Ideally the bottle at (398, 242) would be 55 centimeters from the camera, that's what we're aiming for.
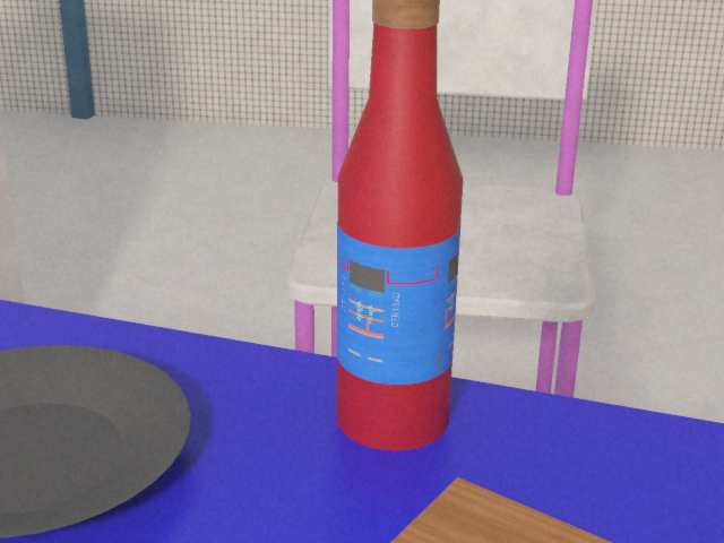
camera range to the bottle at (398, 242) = 52 centimeters
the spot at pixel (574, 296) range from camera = 157 centimeters
